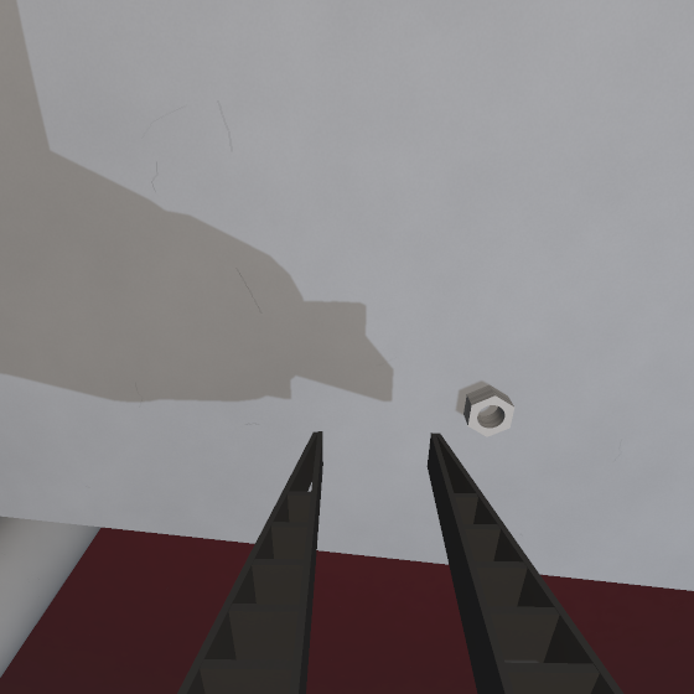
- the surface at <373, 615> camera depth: 149.7 cm
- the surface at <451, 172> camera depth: 14.1 cm
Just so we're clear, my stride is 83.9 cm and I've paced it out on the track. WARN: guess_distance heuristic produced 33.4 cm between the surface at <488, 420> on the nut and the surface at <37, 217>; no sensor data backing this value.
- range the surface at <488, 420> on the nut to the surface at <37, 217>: 17.7 cm
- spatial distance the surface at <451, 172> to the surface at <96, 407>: 16.2 cm
